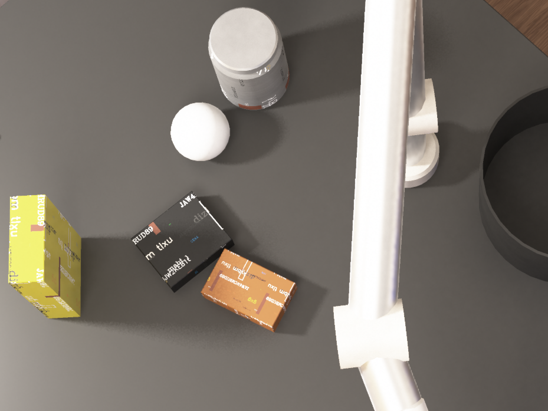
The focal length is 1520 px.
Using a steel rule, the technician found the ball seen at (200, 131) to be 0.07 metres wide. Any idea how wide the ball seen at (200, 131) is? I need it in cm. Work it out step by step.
True span = 7.0 cm (as stated)
So the width is 7.0 cm.
